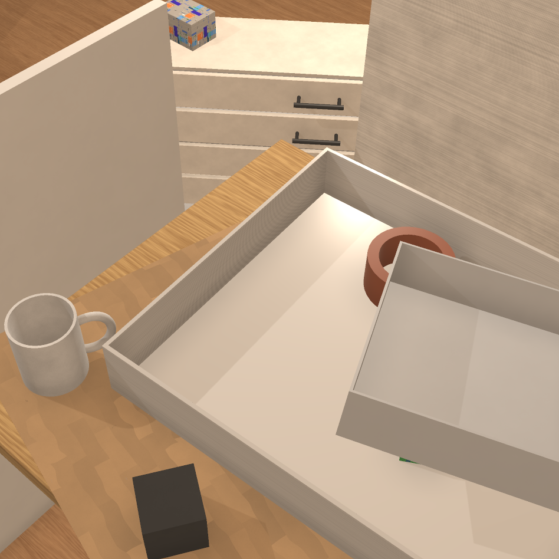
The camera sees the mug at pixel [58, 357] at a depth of 85 cm.
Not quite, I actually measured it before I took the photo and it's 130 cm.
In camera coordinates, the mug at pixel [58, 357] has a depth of 130 cm.
